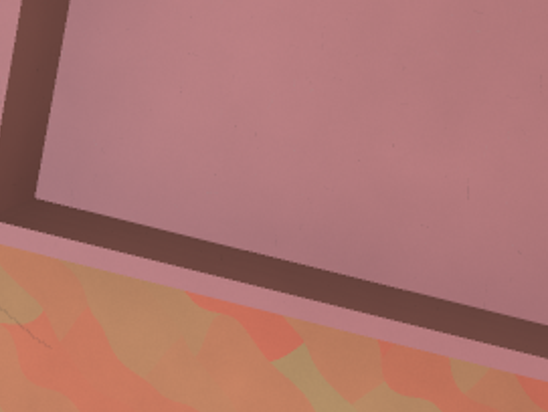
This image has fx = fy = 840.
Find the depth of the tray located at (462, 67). About 9.2 inches from the camera.
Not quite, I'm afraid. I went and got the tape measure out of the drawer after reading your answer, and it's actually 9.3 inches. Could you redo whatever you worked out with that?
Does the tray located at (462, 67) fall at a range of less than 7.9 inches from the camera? no
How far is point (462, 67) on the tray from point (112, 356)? 5.6 inches
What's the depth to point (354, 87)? 9.6 inches.
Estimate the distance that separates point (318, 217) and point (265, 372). Straight line: 2.1 inches.
